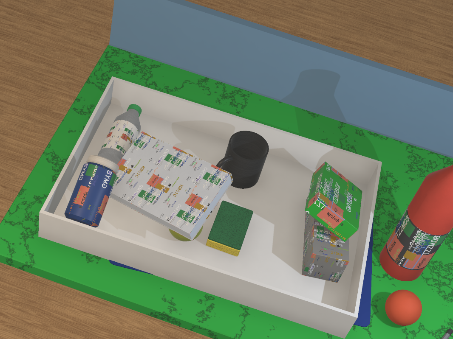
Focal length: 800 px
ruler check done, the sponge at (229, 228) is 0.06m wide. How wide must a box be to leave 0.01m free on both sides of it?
0.08m
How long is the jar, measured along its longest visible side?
0.12m
